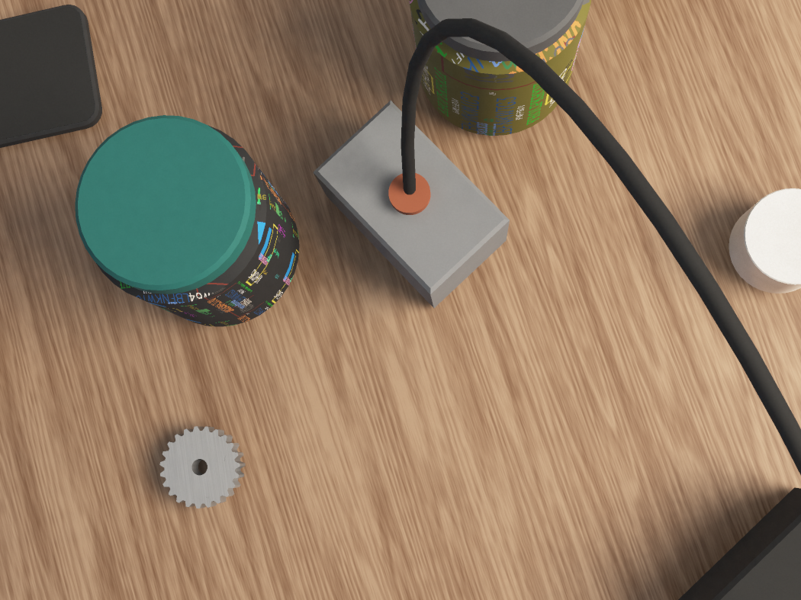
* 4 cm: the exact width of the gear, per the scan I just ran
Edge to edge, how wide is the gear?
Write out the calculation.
Physical size = 4.0 cm (given)
There's nothing to calculate: the width is 4.0 cm.
